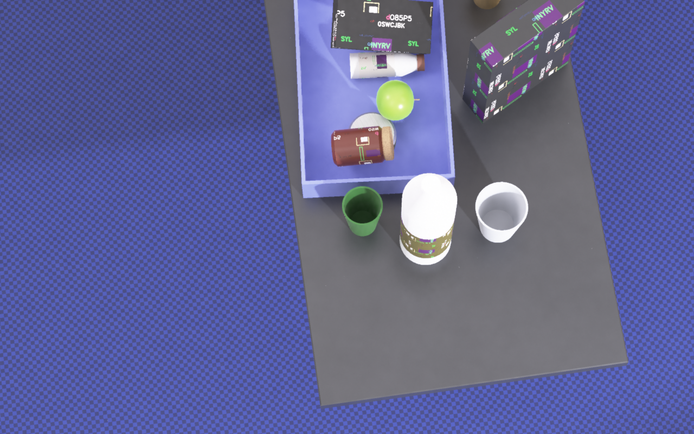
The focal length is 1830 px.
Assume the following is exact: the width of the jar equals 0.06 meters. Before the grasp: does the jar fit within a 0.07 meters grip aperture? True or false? true
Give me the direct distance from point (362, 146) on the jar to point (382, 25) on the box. 0.21 meters
